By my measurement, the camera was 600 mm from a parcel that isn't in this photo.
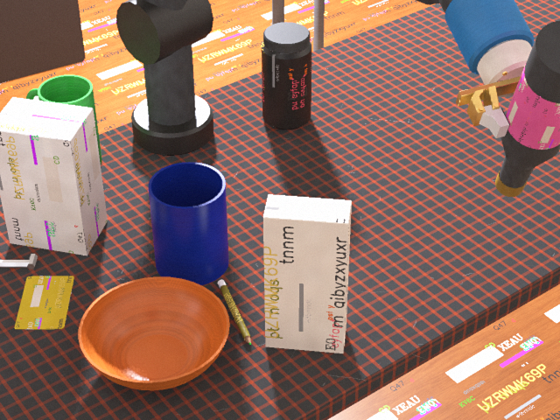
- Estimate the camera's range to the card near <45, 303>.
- It's 1247 mm away.
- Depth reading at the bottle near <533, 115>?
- Roughly 1003 mm.
